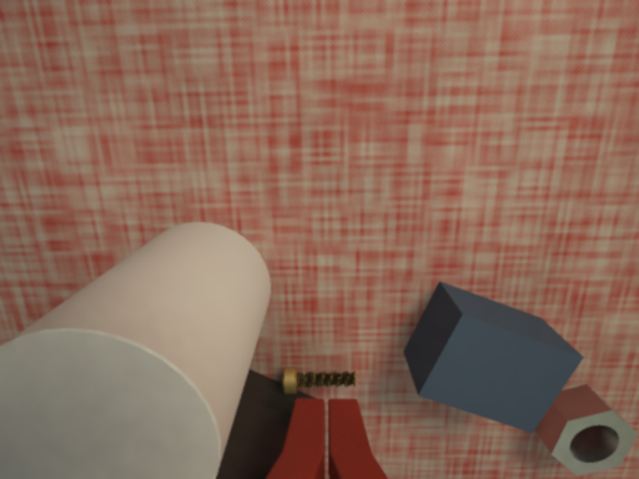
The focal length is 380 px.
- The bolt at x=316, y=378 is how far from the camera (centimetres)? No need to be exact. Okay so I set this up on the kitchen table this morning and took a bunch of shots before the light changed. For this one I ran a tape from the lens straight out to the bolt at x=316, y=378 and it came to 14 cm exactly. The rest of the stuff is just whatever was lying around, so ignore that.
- 14 cm
